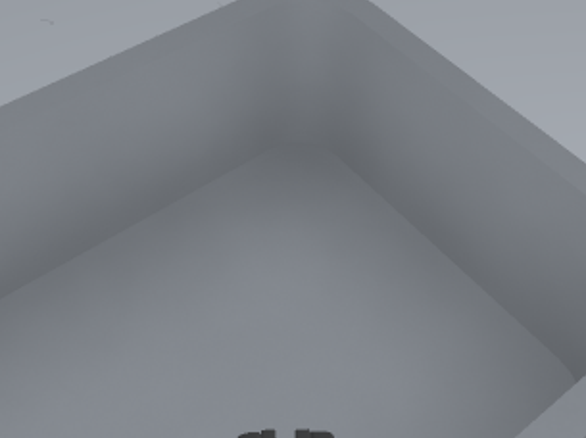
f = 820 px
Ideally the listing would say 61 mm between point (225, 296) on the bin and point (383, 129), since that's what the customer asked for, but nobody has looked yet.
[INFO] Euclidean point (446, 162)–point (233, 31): 61 mm
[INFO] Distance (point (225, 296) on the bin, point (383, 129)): 60 mm
